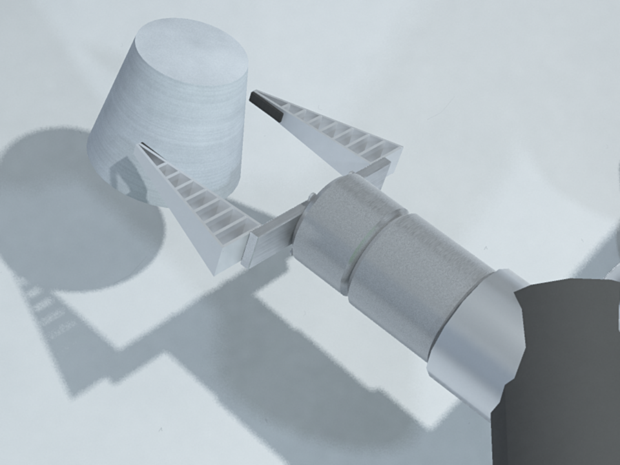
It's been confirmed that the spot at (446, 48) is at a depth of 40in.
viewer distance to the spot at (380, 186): 31.4in.
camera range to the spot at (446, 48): 40in.
